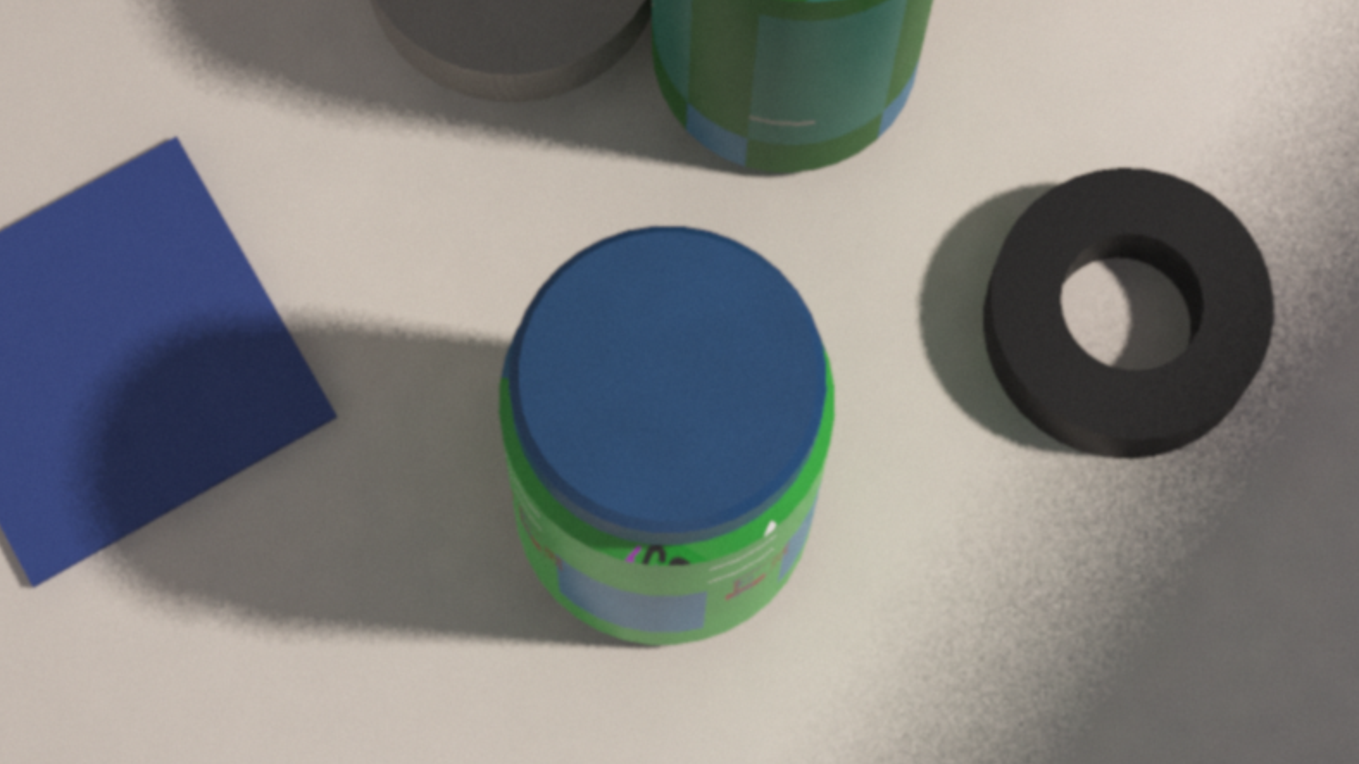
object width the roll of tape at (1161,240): 0.063 m.
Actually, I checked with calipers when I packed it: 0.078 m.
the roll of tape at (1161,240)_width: 0.078 m.
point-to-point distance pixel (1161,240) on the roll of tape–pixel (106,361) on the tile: 0.298 m.
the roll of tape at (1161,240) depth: 0.919 m.
